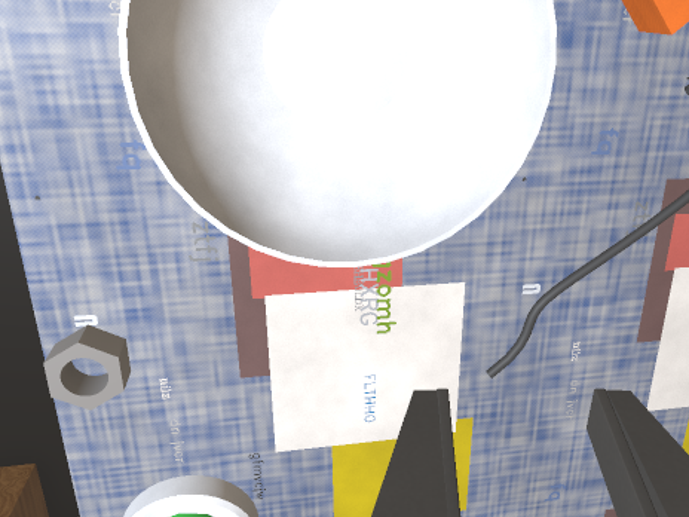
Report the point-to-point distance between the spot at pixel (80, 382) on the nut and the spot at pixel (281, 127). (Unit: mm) 189
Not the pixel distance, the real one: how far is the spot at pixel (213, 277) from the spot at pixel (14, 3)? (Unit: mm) 165
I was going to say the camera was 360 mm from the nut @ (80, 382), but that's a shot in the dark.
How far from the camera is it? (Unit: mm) 373
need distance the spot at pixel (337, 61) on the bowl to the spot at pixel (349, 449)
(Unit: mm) 254
